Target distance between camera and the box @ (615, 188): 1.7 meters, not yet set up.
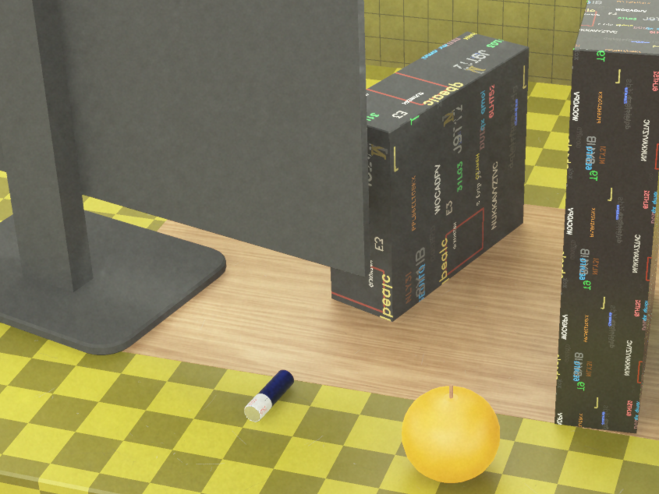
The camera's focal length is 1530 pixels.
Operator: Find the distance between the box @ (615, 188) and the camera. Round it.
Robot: 0.98 meters.
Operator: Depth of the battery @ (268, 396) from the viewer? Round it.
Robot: 1.11 meters.
